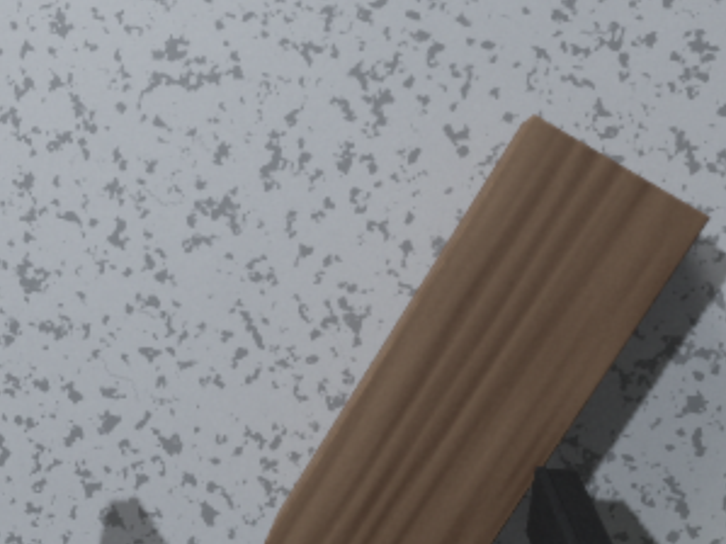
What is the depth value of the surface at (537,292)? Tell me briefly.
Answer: 16.5 centimeters or so.
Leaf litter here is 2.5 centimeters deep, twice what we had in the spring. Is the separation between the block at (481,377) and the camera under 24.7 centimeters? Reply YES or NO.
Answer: YES
